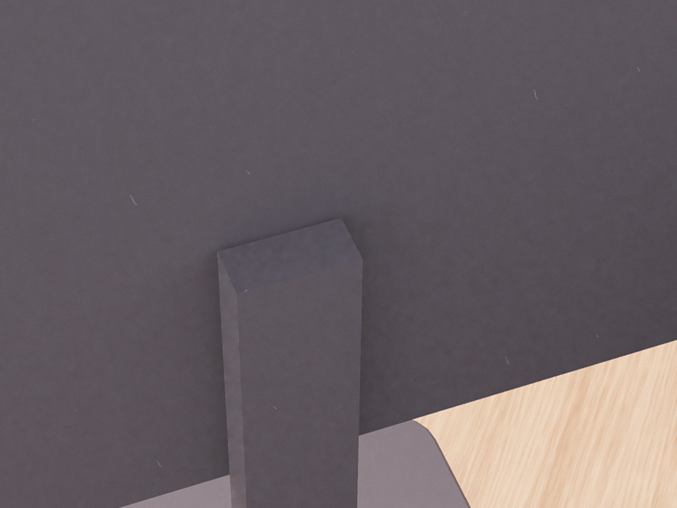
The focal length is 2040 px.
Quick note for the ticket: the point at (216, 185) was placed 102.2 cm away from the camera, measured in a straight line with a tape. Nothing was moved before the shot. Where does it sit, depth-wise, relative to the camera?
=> 102.2 cm
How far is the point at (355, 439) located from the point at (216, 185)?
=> 21.1 cm
